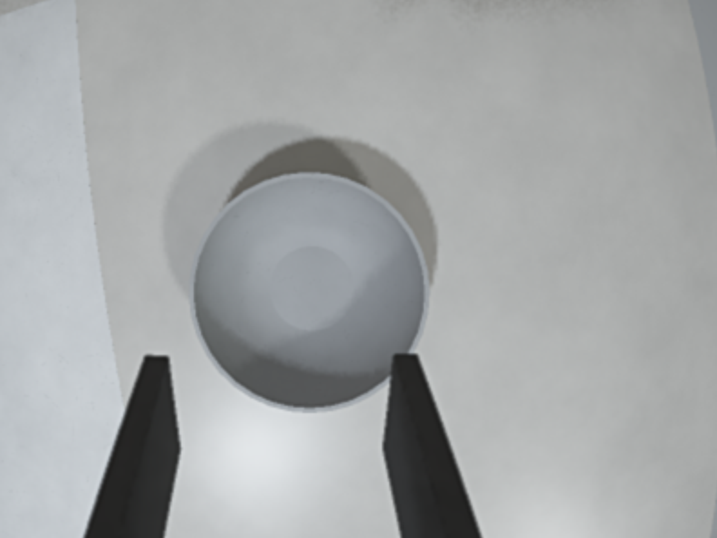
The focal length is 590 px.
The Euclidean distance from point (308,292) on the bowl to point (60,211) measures 19.3 cm.
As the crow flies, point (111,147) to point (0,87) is 11.5 cm.
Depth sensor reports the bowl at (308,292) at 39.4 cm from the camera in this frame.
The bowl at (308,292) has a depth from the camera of 39.4 cm.
